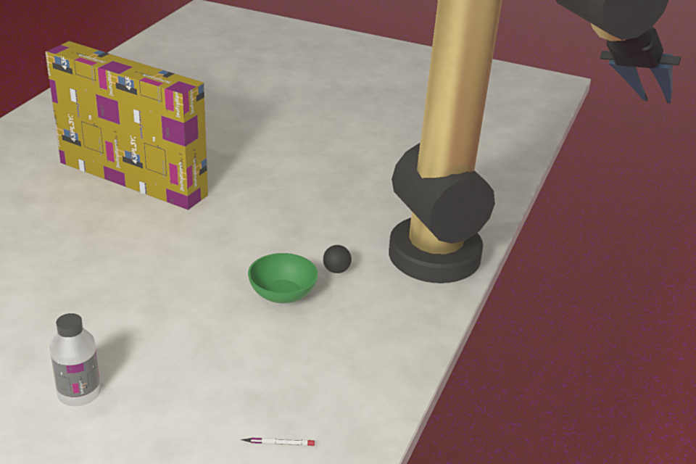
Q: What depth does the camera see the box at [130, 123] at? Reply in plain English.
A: 1533 mm from the camera.
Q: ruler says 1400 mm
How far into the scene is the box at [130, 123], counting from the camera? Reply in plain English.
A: The depth is 1400 mm.
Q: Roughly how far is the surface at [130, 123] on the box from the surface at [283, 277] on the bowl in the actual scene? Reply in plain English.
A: It comes to 335 mm.
